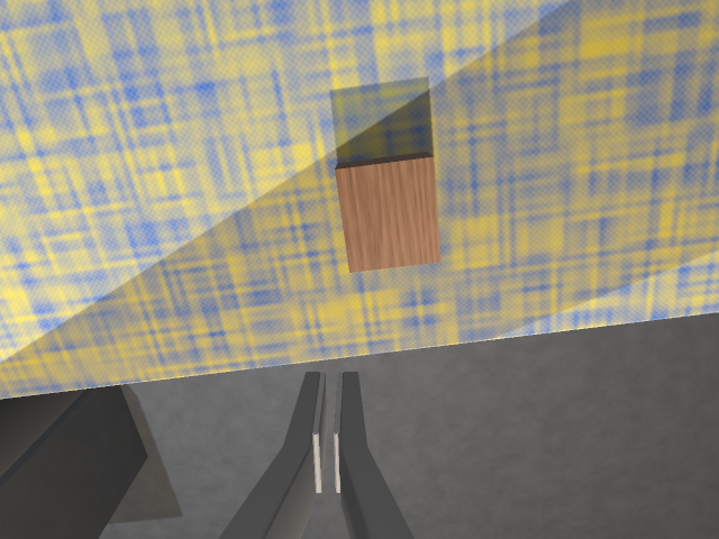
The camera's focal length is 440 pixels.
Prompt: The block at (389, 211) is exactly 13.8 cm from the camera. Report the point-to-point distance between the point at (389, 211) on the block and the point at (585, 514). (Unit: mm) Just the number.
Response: 1283

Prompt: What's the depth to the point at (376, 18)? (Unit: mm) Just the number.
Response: 133

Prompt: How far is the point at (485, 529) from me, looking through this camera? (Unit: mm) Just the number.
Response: 1129

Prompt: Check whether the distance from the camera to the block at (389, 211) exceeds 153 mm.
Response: no

